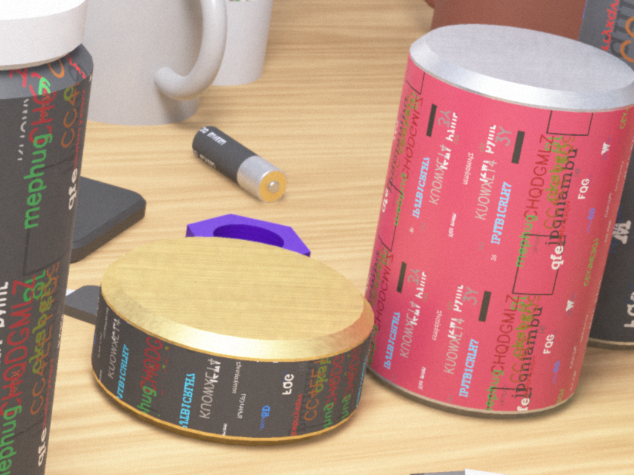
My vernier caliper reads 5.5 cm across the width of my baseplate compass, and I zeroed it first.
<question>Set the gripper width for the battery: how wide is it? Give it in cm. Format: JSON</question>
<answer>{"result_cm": 1.4}</answer>
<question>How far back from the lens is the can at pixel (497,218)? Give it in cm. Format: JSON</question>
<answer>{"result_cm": 61}</answer>
